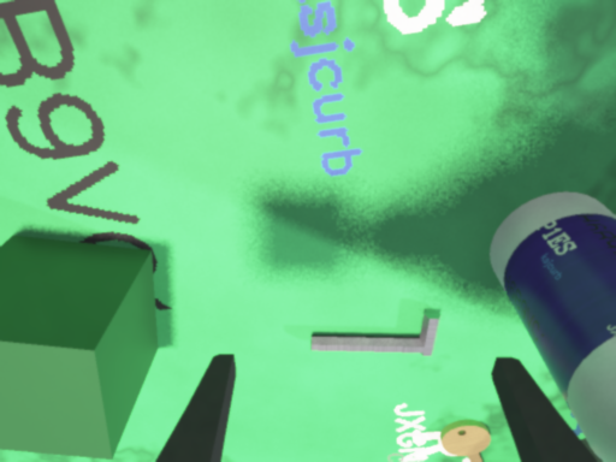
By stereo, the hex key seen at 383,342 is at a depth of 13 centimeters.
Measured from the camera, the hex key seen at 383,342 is 13 centimeters away.
